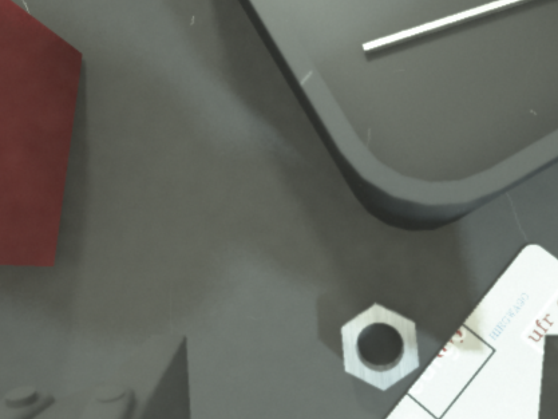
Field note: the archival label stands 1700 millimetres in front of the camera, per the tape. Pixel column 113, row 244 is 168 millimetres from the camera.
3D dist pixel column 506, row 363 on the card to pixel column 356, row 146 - 83 millimetres.
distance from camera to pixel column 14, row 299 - 172 millimetres.
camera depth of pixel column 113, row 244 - 168 millimetres.
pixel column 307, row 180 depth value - 159 millimetres.
